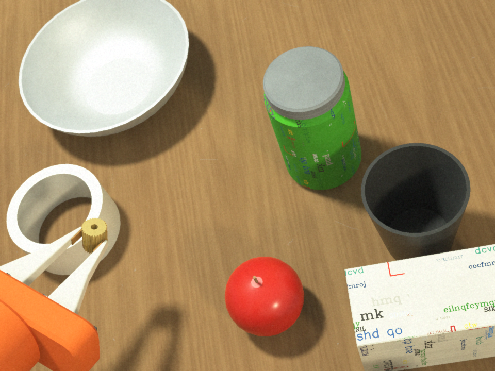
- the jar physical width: 7.1 centimetres
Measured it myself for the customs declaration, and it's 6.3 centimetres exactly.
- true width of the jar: 6.3 centimetres
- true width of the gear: 1.8 centimetres
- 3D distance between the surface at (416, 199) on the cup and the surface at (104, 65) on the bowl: 34.6 centimetres
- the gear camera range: 57.4 centimetres
